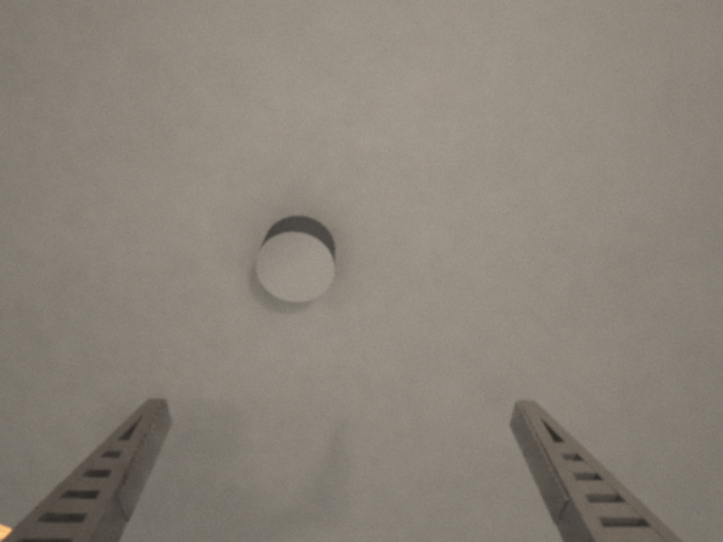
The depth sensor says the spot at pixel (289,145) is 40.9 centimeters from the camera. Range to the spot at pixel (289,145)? 40.9 centimeters
